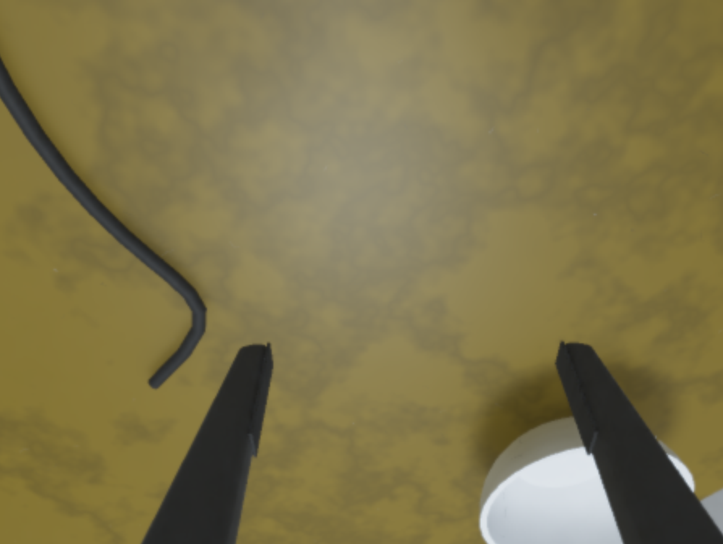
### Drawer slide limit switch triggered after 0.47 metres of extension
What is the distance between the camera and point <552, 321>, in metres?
Somewhere near 0.26 metres.

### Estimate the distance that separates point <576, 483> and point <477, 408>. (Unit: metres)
0.08 metres

